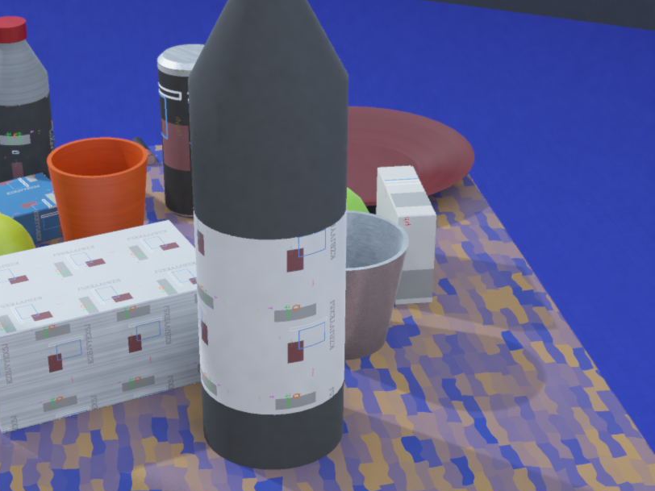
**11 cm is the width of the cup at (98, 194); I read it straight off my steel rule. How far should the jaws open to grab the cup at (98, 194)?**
11 cm

